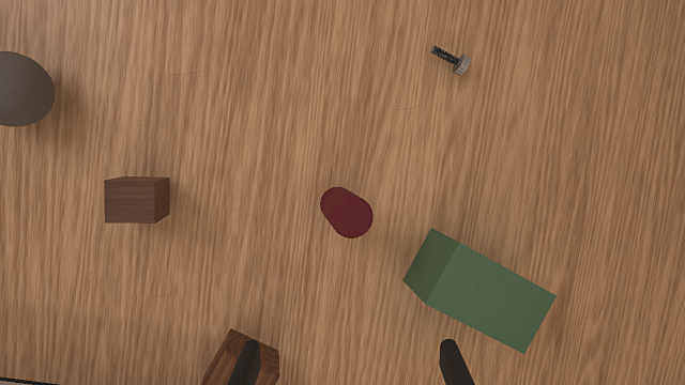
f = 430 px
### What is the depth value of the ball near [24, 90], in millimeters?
238 millimeters

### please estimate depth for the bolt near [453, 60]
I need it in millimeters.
303 millimeters

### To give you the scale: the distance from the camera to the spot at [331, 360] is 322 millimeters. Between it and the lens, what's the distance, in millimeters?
322 millimeters

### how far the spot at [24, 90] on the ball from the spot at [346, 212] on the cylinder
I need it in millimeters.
191 millimeters

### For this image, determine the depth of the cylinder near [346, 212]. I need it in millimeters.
250 millimeters

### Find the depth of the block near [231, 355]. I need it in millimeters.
271 millimeters

